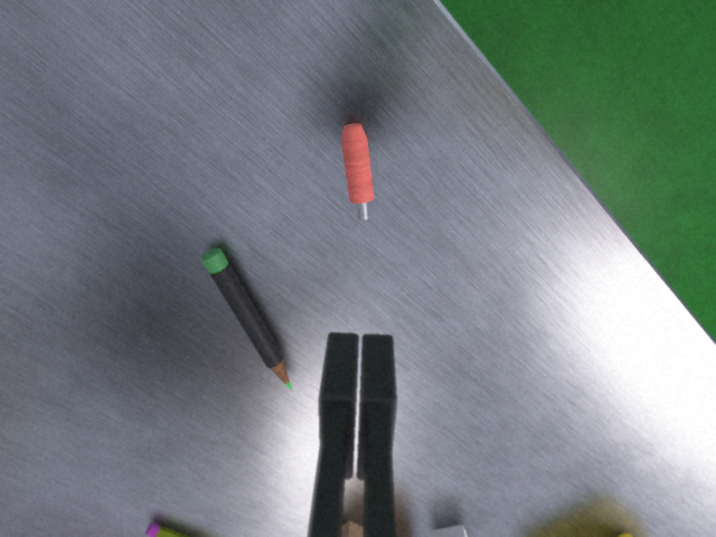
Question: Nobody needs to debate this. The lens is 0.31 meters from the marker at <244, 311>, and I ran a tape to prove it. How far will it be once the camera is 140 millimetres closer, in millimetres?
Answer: 170 millimetres.

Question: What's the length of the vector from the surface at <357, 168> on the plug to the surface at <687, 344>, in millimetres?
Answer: 303 millimetres.

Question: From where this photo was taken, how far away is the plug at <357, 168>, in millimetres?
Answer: 256 millimetres.

